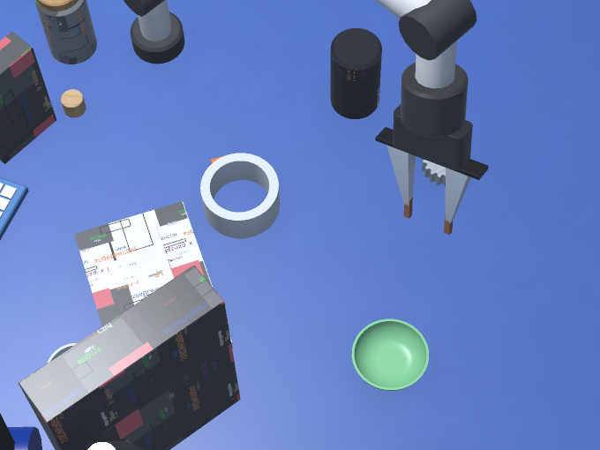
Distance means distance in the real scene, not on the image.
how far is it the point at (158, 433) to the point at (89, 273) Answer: 0.8 feet
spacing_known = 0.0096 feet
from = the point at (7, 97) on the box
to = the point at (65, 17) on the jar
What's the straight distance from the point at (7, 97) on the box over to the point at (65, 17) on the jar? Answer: Roughly 0.5 feet. The 0.0096 feet figure must have the wrong number or unit.
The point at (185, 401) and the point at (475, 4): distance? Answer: 2.4 feet
